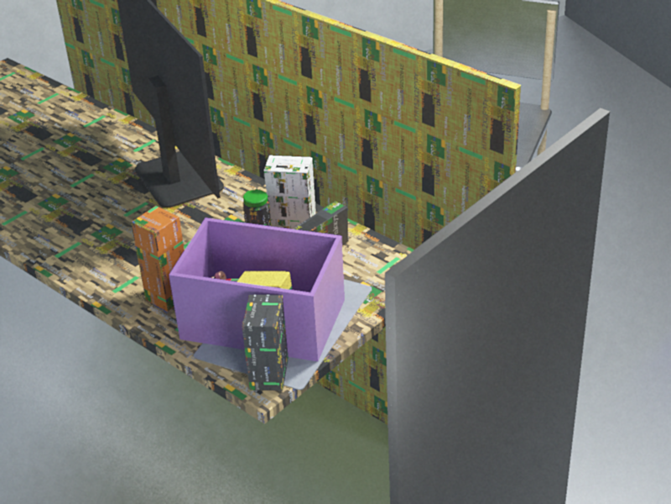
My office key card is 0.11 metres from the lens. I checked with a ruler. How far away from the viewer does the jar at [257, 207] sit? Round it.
2.6 metres
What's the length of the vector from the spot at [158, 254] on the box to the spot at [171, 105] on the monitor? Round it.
0.5 metres
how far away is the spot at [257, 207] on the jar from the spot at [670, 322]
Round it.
1.7 metres
